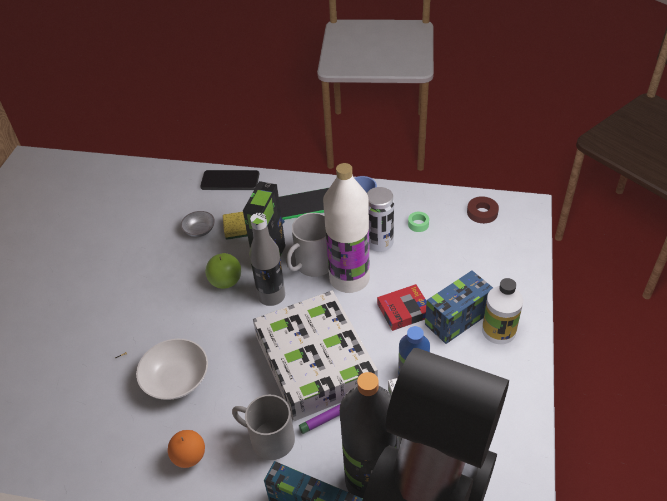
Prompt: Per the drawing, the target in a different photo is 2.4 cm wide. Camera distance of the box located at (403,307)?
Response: Roughly 148.1 cm

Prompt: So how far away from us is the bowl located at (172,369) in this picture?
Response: Roughly 143 cm

